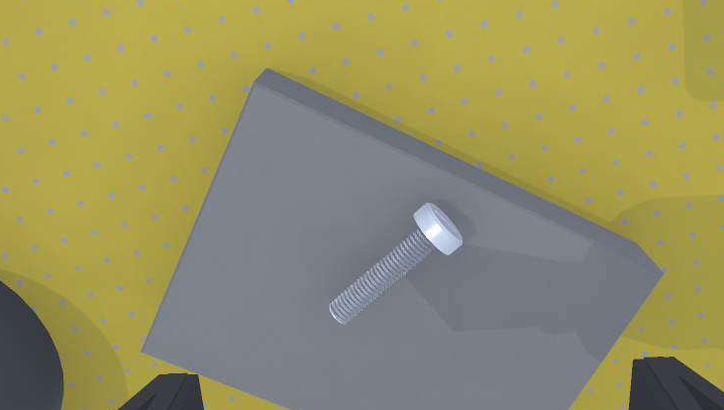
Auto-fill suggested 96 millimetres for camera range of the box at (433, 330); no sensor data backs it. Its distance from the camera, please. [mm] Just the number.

205

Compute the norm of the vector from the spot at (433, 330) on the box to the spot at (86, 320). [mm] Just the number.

121

